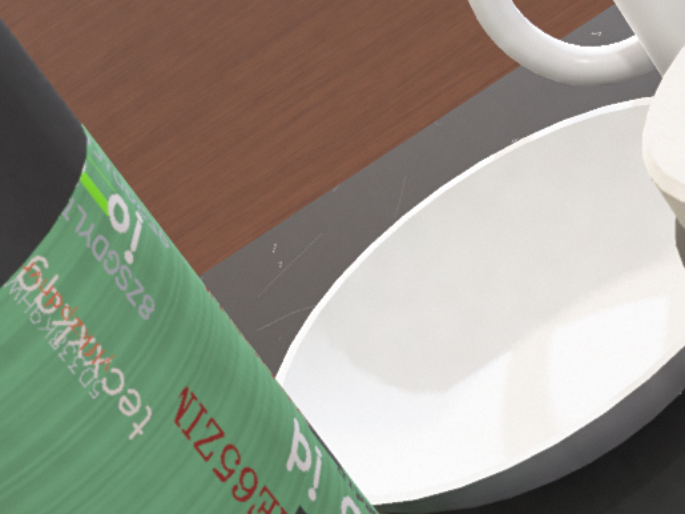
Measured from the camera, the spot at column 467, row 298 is 740 mm away.
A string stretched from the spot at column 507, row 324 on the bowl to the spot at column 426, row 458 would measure 47 mm.
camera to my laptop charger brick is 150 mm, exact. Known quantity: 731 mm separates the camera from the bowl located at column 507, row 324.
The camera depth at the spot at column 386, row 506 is 653 mm.
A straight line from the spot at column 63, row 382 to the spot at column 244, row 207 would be 2301 mm long.
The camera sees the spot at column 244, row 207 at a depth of 2827 mm.
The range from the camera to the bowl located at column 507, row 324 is 731 mm.
